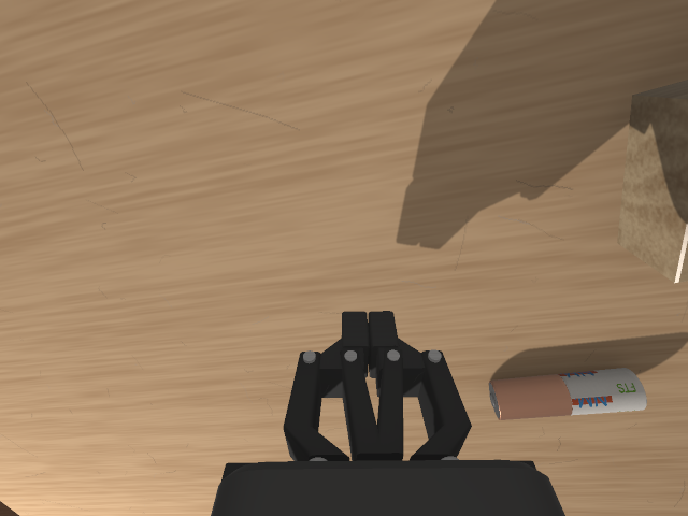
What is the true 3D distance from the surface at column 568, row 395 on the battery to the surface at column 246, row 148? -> 20 centimeters.
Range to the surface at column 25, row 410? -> 25.1 centimeters.
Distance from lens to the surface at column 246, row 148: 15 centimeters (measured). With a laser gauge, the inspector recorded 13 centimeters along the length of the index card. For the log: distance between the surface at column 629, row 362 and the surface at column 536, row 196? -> 12.7 centimeters.
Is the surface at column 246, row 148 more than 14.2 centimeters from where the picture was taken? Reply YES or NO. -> YES.
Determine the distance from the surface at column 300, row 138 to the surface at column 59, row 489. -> 44.3 centimeters.
